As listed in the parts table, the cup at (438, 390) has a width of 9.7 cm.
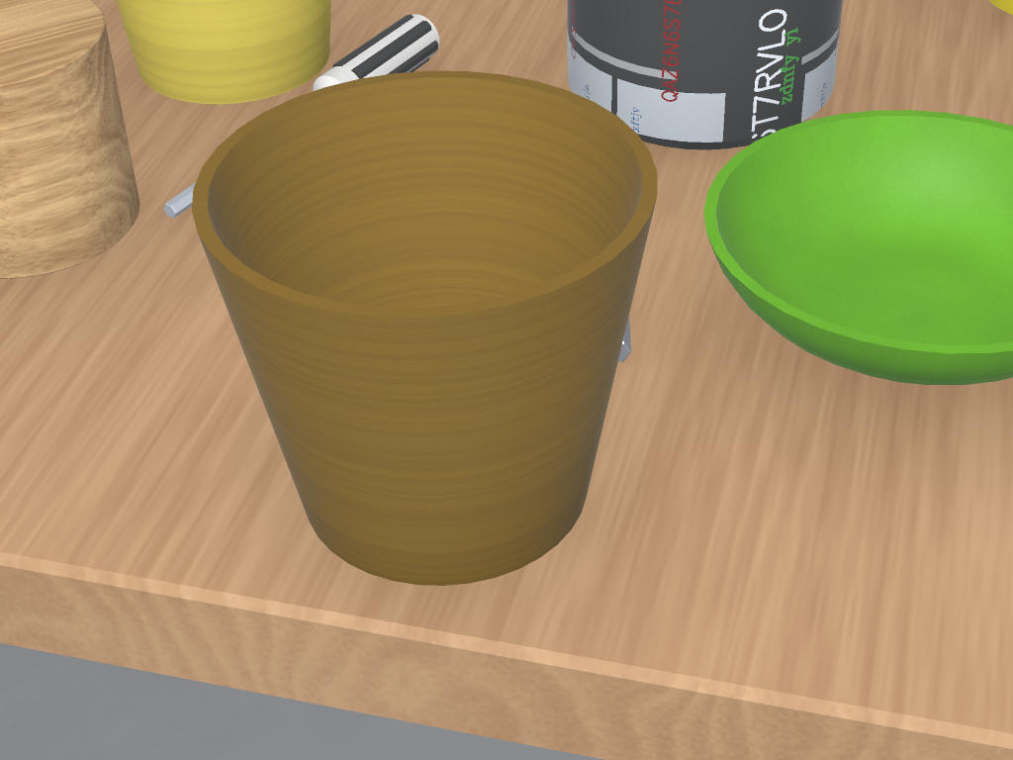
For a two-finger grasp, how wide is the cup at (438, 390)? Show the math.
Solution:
Real size ≈ 9.7 cm (from the question)
Answer: 9.7 cm
